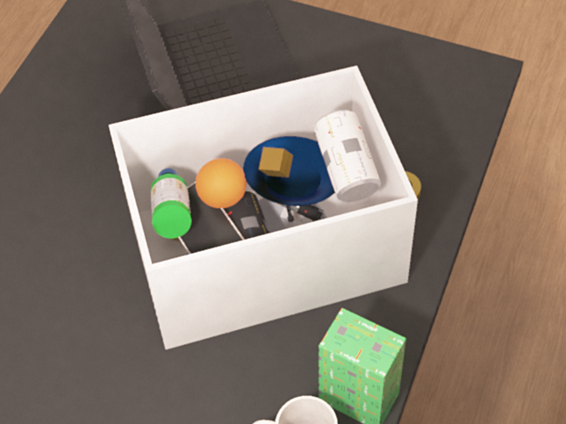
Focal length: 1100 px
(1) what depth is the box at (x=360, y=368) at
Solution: Approx. 4.7 feet.
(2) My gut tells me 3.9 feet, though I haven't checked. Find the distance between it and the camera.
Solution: Approx. 4.7 feet.
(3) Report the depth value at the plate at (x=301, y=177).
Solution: Approx. 5.4 feet.
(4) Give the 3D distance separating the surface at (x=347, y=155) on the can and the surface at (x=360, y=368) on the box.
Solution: Approx. 1 foot.
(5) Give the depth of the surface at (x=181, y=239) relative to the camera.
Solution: Approx. 5.4 feet.
